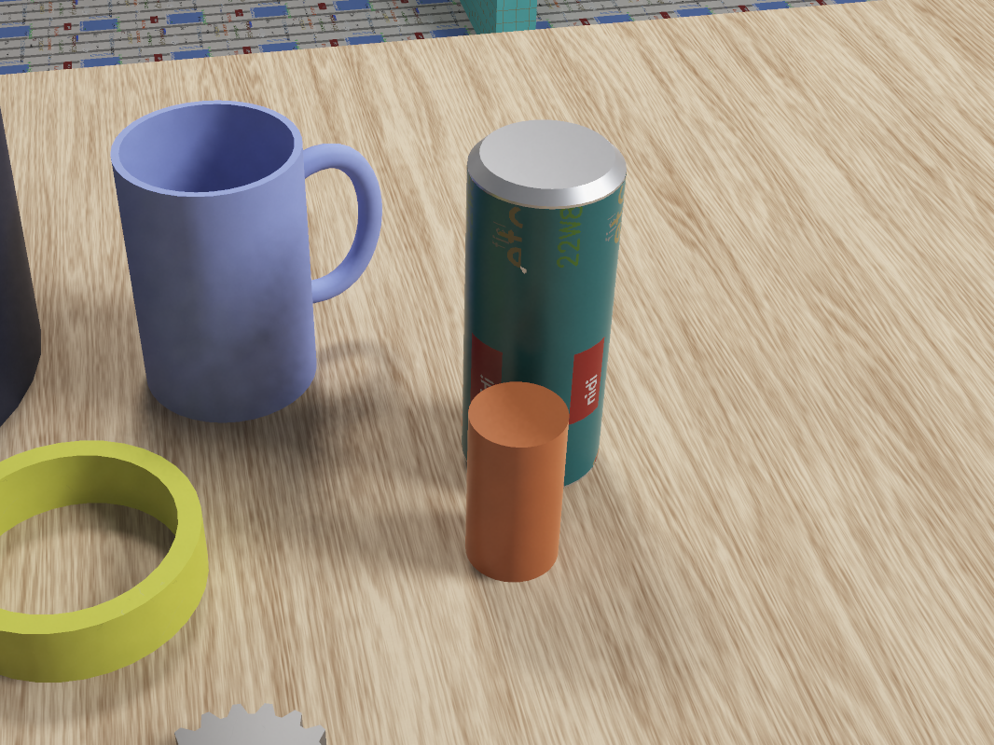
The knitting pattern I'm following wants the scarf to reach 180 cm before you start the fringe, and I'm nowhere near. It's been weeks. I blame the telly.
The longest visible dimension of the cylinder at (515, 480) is 7 cm.
